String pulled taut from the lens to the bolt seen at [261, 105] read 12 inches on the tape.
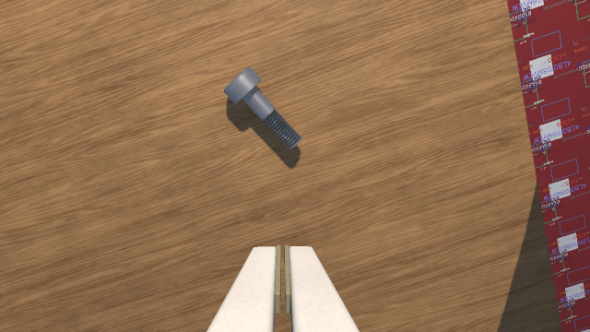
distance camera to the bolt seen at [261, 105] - 12 inches
